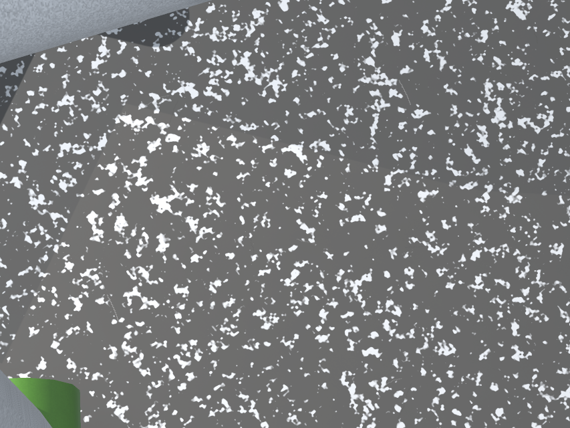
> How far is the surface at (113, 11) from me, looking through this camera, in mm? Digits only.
638
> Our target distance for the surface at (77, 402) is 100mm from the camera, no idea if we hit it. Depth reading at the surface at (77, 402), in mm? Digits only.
1077
